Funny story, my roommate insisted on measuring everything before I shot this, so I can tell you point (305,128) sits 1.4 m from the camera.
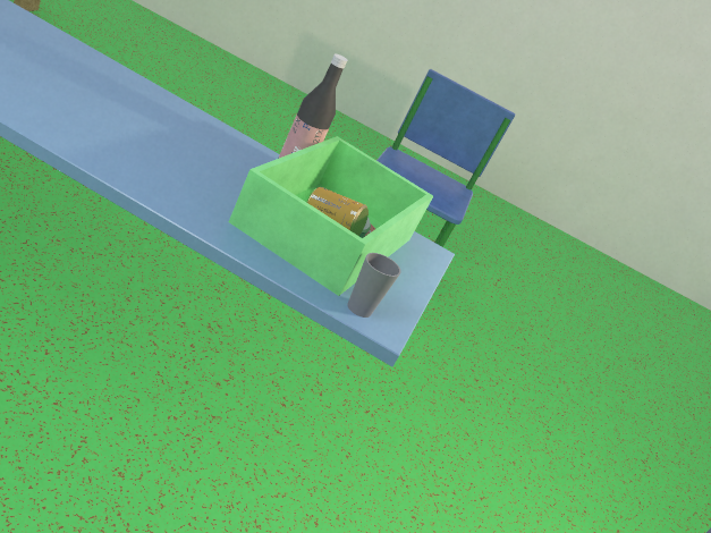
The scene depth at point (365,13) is 3.99 m.
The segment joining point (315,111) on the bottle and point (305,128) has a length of 0.04 m.
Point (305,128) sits 1.4 m from the camera.
